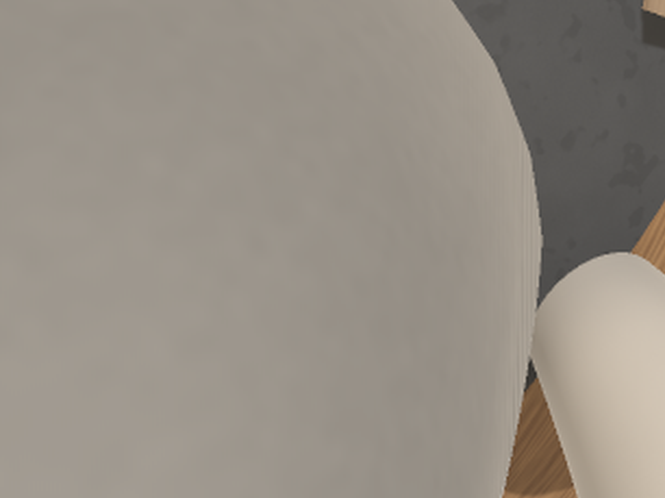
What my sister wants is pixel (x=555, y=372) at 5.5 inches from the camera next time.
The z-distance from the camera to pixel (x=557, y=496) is 10.8 inches.
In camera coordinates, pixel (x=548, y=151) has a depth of 6.8 inches.
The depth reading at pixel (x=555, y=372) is 7.2 inches.
